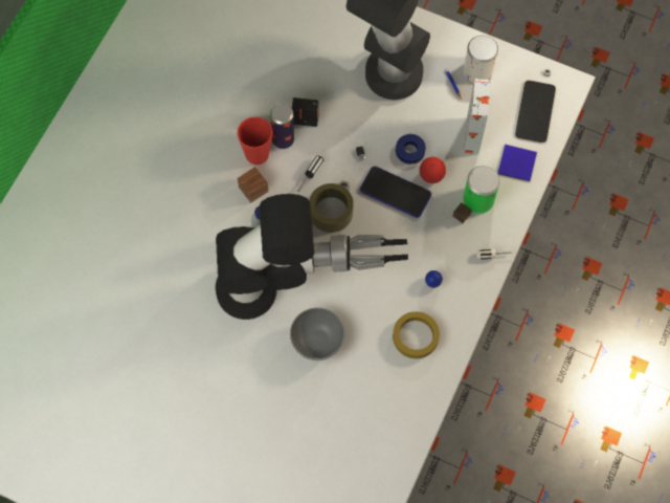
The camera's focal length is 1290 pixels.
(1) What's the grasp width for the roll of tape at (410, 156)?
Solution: Maybe 0.2 feet.
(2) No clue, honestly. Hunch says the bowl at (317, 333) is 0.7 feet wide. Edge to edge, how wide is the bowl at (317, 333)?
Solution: Approximately 0.4 feet.
